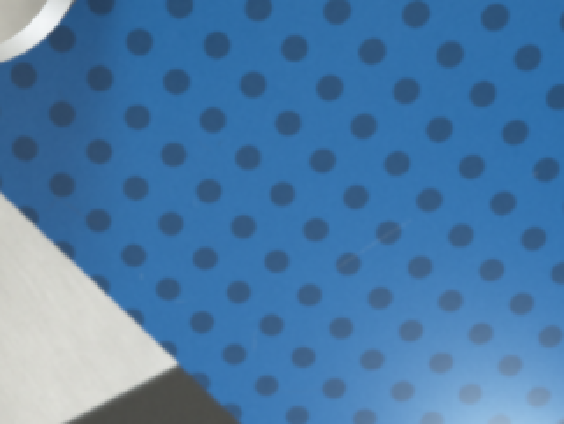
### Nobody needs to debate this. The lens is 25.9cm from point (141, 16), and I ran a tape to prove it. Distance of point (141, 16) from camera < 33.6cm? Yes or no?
Yes

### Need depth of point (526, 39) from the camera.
27.3cm

